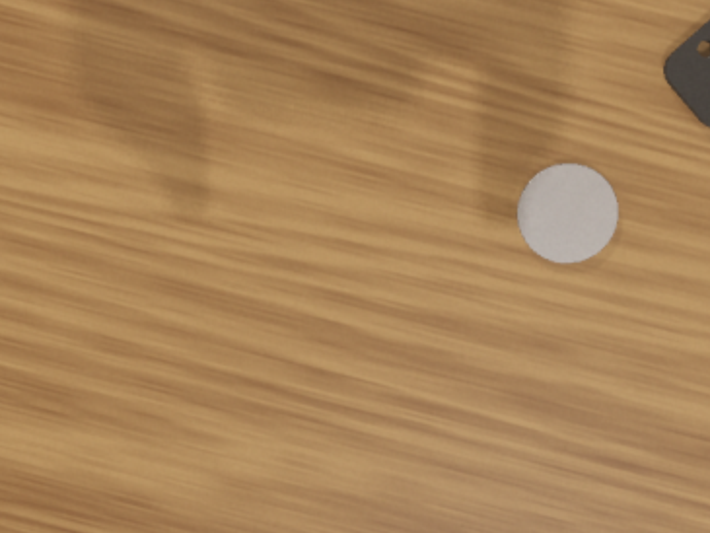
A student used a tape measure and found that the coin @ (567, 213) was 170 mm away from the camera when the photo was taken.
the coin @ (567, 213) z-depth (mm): 170
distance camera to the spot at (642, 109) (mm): 167
